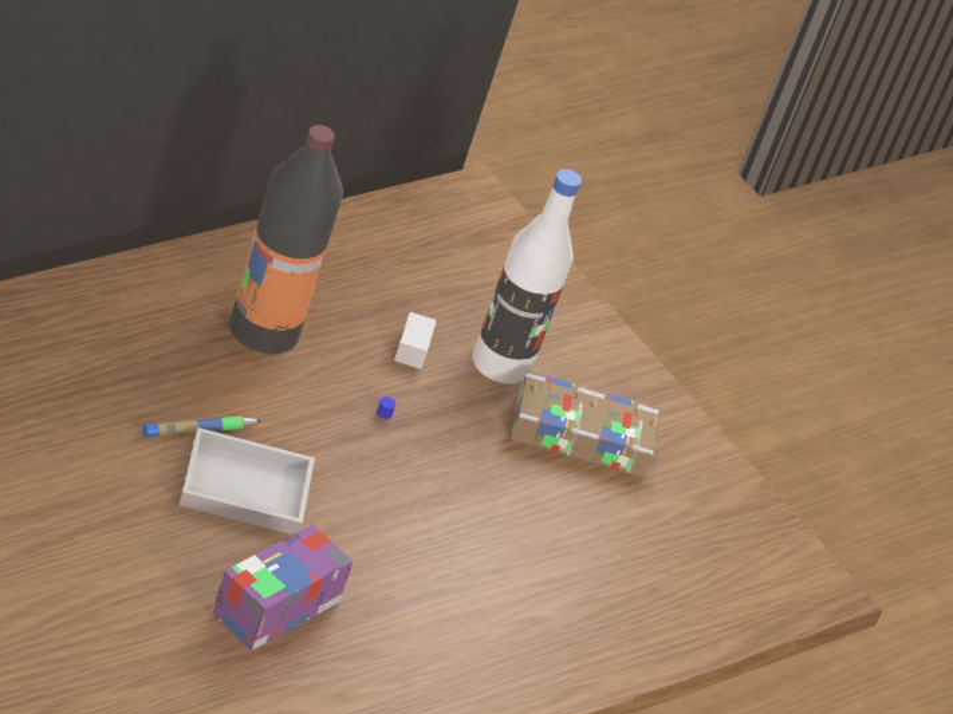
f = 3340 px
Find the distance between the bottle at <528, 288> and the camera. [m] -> 4m
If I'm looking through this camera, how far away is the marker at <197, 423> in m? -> 3.91m
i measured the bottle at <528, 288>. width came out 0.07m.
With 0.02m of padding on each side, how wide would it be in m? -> 0.11m
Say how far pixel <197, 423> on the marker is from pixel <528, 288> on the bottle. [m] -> 0.42m
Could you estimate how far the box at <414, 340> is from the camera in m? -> 3.95m
